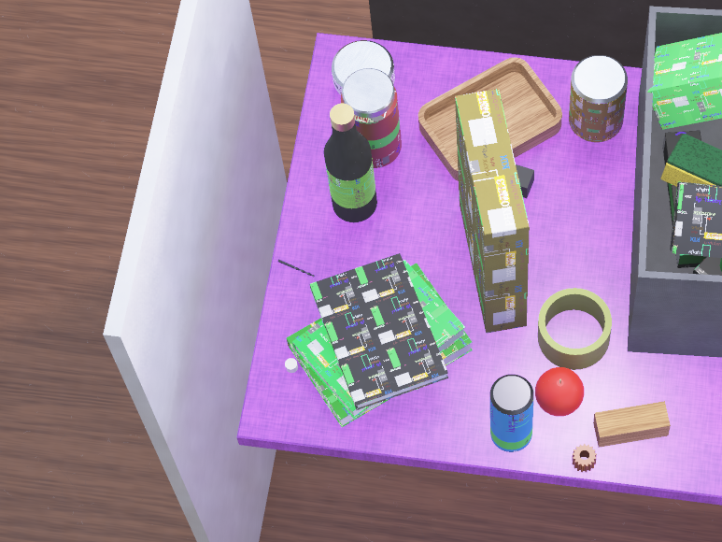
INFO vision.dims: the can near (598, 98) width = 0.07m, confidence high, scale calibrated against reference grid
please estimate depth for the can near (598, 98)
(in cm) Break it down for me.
True size ≈ 7.0 cm (as stated)
Edge pixels: (569, 97), (624, 100)
Size in the image = √((624 − 569)² + (100 − 97)²) = 55 px
Focal length ≈ 1960 px
Depth = focal length × true size ÷ size in the image = 1960 × 7.0 ÷ 55 = 249.5 cm
